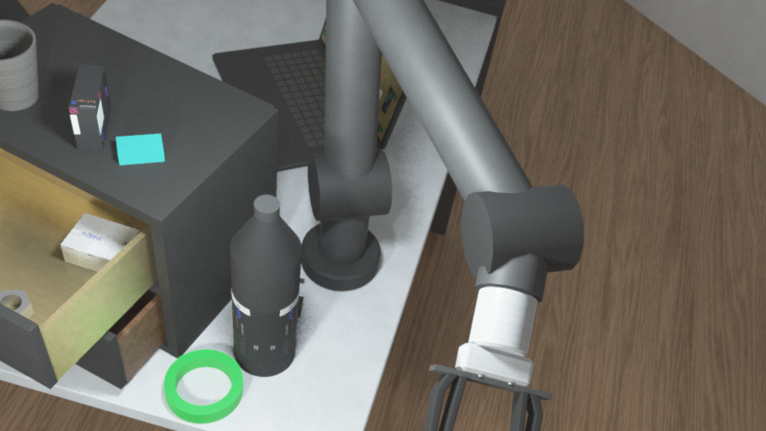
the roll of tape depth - 117.2 cm
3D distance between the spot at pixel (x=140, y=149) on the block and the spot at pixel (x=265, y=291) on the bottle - 22.6 cm
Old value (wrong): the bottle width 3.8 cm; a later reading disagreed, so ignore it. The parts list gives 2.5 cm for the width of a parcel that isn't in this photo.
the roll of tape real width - 10.4 cm
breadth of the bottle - 8.5 cm
